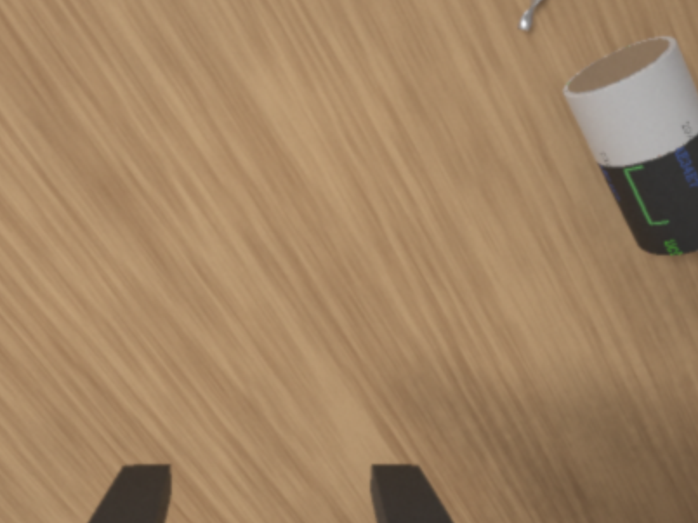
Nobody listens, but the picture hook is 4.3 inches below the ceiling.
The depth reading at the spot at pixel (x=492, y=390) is 7.9 inches.
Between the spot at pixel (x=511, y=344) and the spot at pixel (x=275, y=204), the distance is 3.4 inches.
